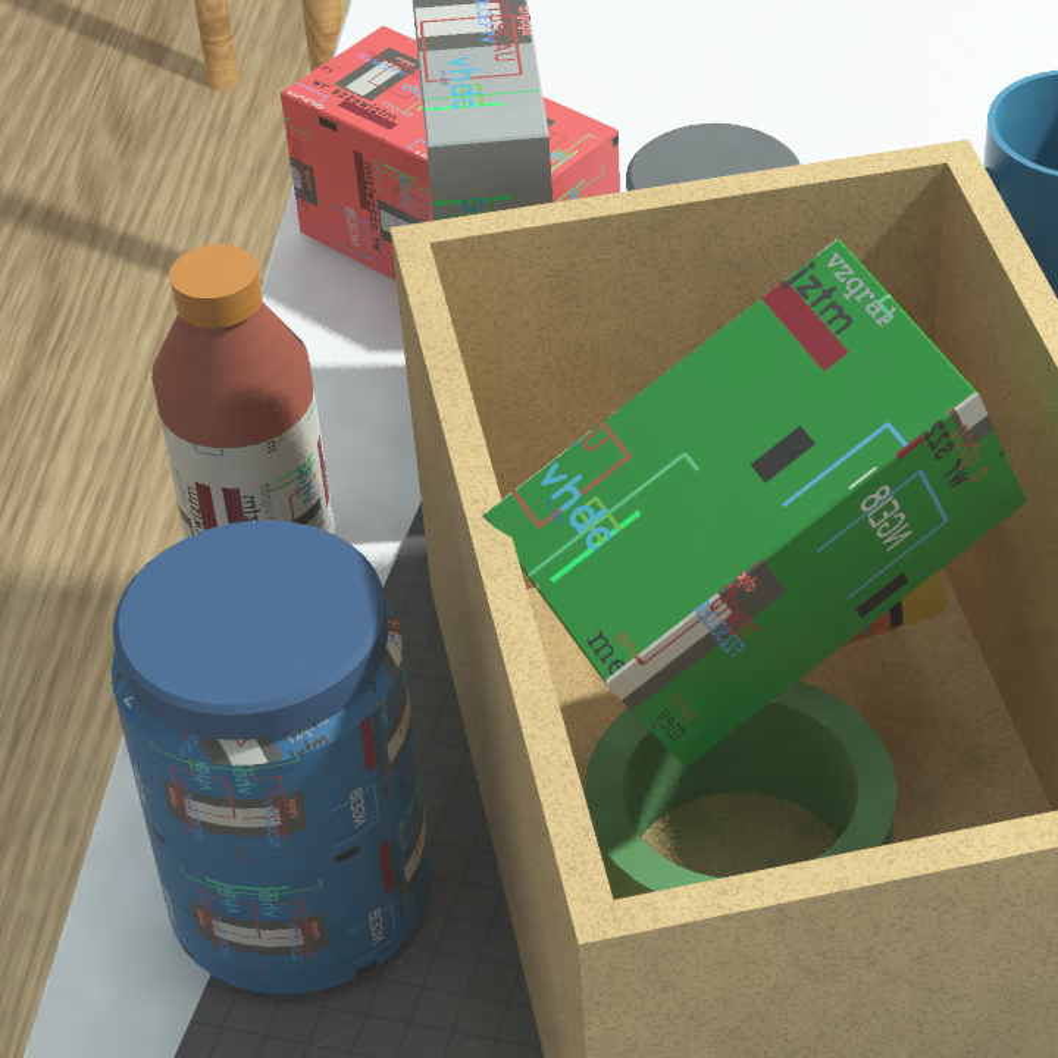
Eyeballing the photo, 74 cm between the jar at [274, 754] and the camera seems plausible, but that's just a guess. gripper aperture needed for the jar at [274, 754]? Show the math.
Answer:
Distance ~ 77.6 cm
Endpoints: (139, 790), (411, 723)
Span in pixels = sqrt((411 - 139)**2 + (790 - 723)**2) = 280 px
Focal length ~ 2550 px
True span = distance * span in pixels / focal length = 77.6 * 280 / 2550 = 8.5 cm
